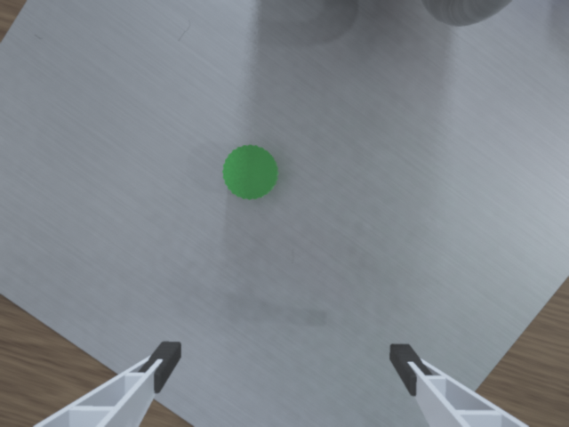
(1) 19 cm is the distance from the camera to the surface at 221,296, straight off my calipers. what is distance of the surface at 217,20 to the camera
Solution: 18 cm
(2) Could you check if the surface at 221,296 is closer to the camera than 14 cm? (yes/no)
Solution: No
